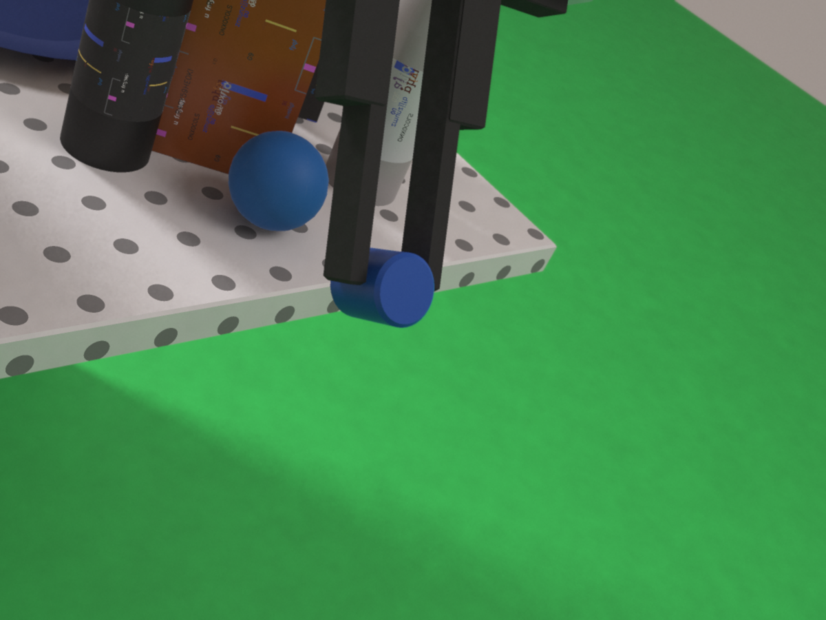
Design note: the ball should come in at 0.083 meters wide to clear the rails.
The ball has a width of 0.065 meters.
